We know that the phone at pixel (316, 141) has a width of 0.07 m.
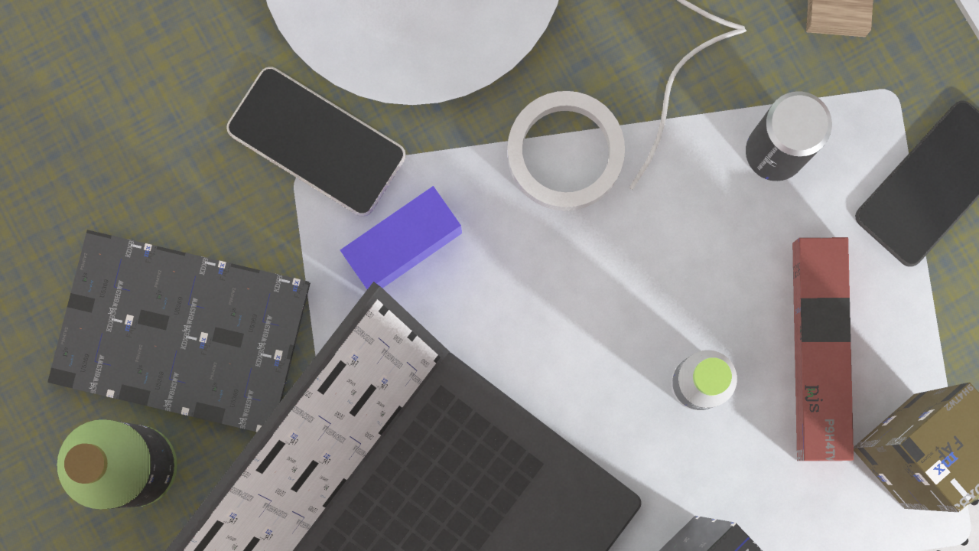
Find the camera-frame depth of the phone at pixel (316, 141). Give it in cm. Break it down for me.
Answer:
Real size: about 7.0 cm (your figure)
Opposite edges: (294, 176), (337, 106)
Apparent size = sqrt((337 - 294)^2 + (176 - 106)^2) = 82 px
Focal length: about 1870 px
Depth = focal length * real size / apparent size = 1870 * 7.0 / 82 = 159.6 cm
